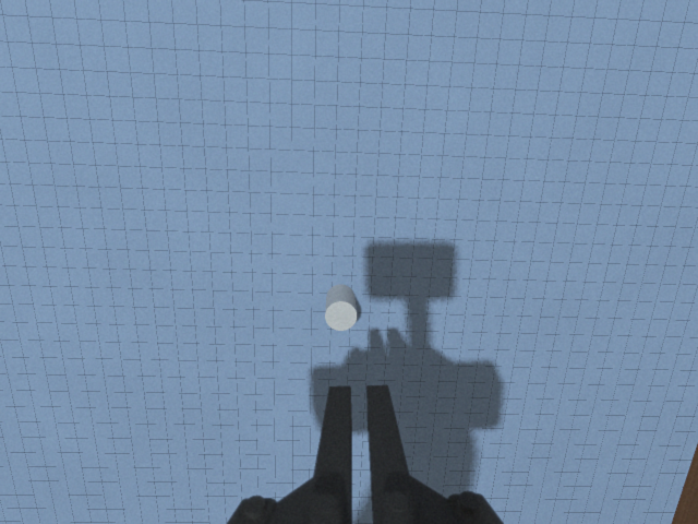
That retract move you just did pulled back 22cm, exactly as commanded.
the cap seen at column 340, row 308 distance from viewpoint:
25.4cm
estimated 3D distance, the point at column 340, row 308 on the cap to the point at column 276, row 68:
14.4cm
